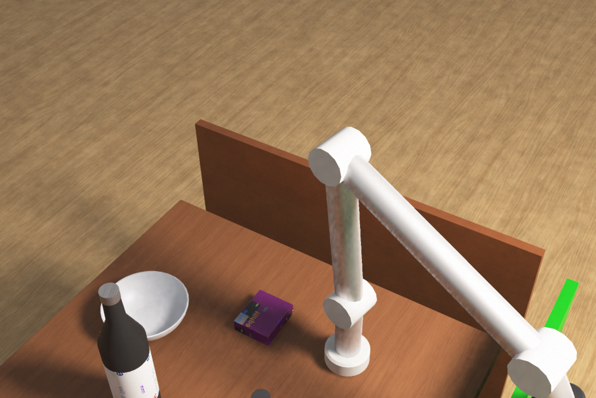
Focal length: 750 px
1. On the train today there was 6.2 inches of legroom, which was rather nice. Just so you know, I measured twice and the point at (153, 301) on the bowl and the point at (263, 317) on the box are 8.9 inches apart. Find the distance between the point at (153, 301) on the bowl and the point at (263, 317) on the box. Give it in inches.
8.9 inches
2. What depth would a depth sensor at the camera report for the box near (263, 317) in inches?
55.5 inches
